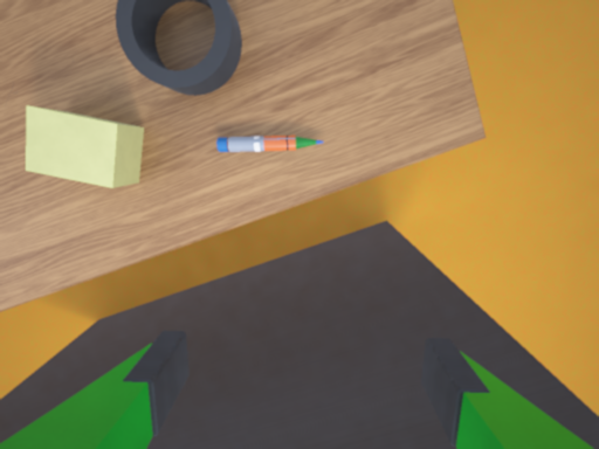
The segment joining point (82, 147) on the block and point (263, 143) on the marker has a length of 17.5 centimeters.
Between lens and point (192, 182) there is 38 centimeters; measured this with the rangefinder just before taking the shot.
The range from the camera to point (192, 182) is 38 centimeters.
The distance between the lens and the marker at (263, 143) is 35.3 centimeters.
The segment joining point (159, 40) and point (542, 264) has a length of 154 centimeters.
